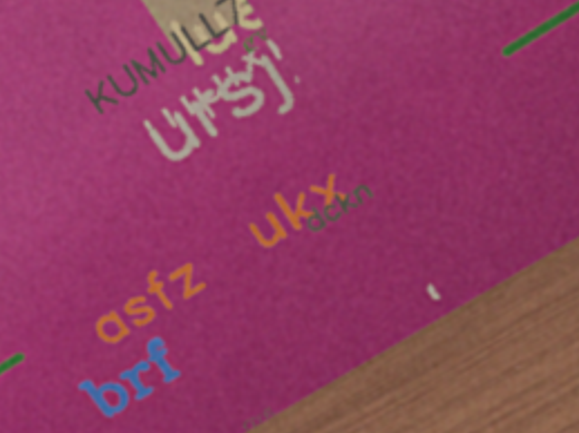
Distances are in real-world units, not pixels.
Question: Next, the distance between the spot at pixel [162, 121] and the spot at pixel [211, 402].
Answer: 15.1 cm

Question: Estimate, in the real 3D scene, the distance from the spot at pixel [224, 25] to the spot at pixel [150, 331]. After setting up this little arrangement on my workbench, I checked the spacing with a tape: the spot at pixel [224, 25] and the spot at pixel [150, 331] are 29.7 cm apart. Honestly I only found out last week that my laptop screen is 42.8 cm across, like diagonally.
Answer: 29.7 cm

